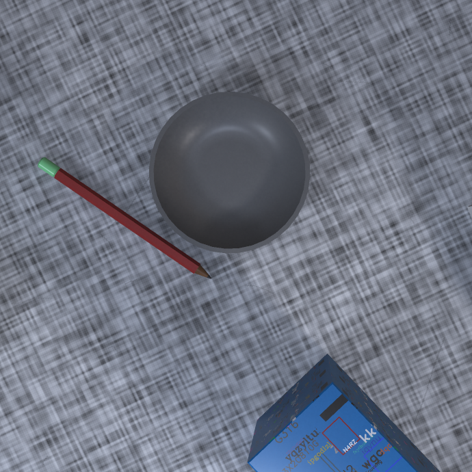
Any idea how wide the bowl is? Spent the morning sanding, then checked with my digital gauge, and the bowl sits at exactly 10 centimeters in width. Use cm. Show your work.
Physical size ≈ 10.0 cm (your figure)
No estimate is needed, so the answer is 10.0 cm.
